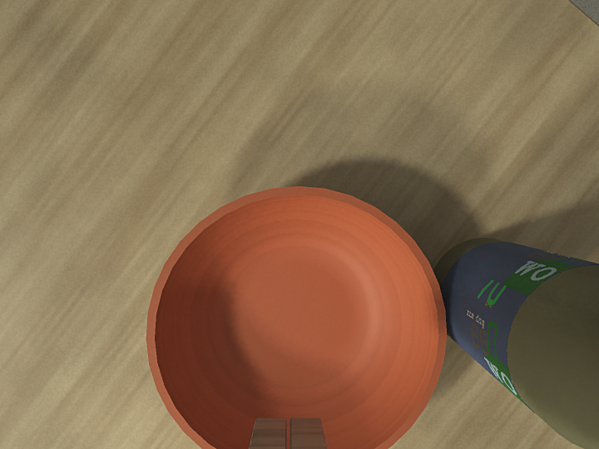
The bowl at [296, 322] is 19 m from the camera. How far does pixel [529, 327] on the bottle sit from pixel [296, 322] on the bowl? 9.5 cm
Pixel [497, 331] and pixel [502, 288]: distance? 1.4 cm
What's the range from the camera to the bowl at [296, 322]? Roughly 19.4 cm. The 19 m figure must have the wrong number or unit.
